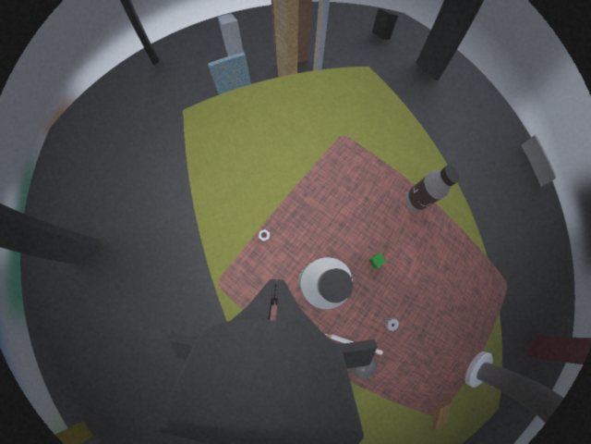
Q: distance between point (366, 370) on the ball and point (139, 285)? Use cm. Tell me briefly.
About 128.6 cm.
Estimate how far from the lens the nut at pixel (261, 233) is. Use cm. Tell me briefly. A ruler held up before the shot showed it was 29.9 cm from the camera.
The stated value is 29.9 cm.
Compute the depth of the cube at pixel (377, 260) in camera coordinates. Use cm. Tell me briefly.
Depth: 27.8 cm.
